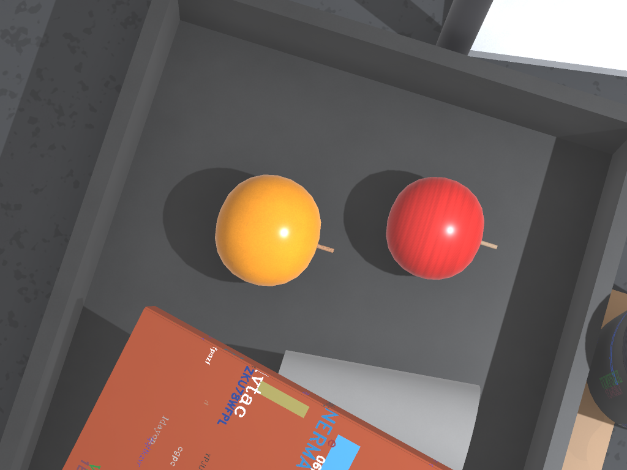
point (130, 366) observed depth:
94.9cm
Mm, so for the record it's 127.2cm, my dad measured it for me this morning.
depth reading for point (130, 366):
127.2cm
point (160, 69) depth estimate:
141.1cm
